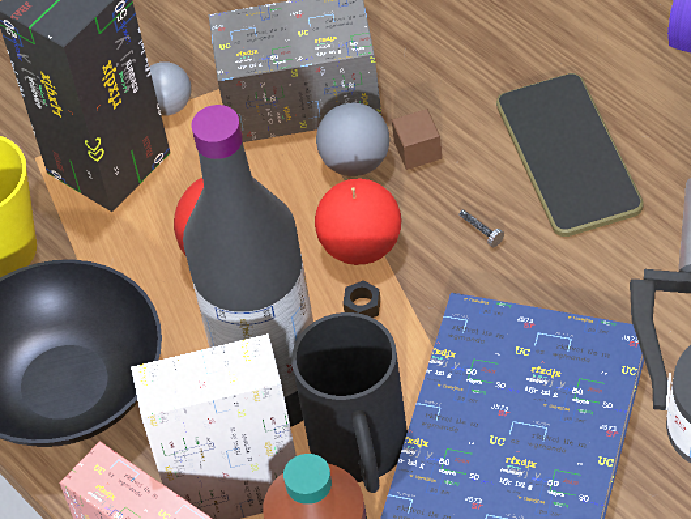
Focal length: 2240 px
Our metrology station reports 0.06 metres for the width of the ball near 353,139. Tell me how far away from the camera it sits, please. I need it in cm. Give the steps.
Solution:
Actual size = 6.0 cm (given)
Edges: (316, 139), (388, 139)
Apparent size = 388 - 316 = 72 px
Distance from the camera = focal length · actual size / apparent size = 2240 · 6.0 / 72 = 186.7 cm
